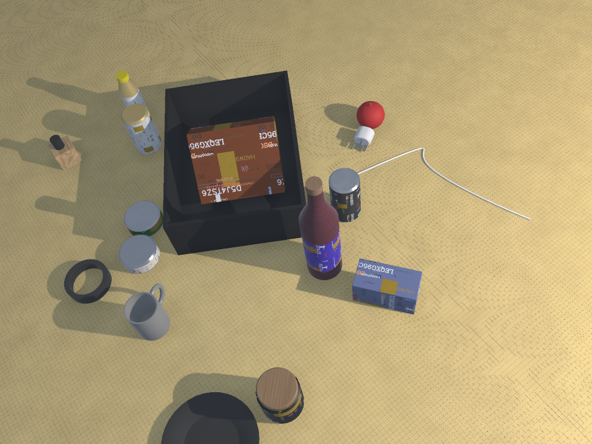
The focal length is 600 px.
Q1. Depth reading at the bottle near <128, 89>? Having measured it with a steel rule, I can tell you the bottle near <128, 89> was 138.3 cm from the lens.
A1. 138.3 cm

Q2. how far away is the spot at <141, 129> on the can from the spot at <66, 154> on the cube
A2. 19.6 cm

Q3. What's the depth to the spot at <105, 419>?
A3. 108.4 cm

